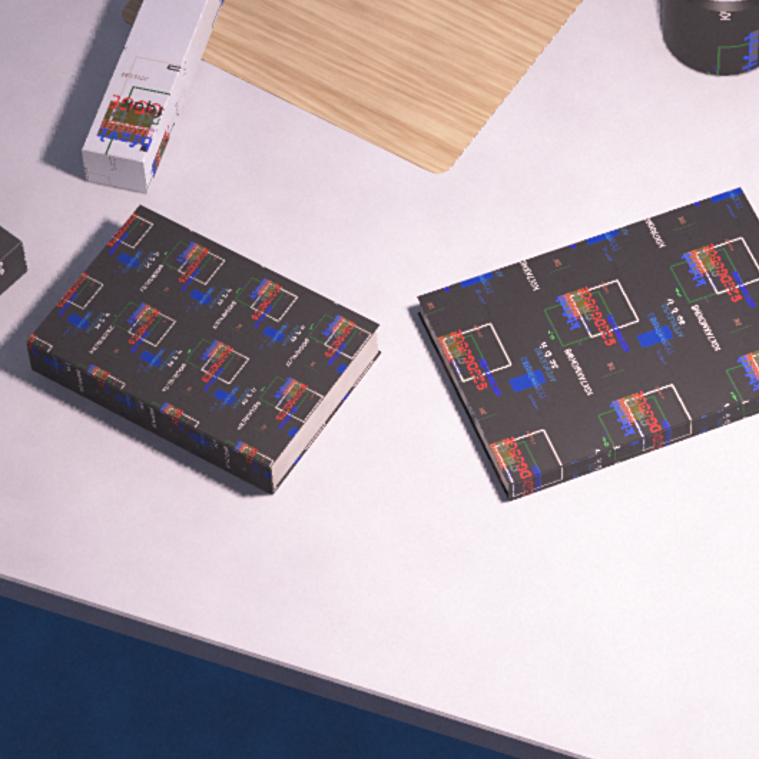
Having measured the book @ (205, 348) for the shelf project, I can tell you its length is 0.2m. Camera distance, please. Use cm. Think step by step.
Real size = 20.0 cm (your figure)
Edge pixels: (78, 280), (334, 414)
Size in the image = sqrt((334 - 78)^2 + (414 - 280)^2) = 289 px
Focal length: about 3930 px
Distance = focal length * real size / size in the image = 3930 * 20.0 / 289 = 272.0 cm
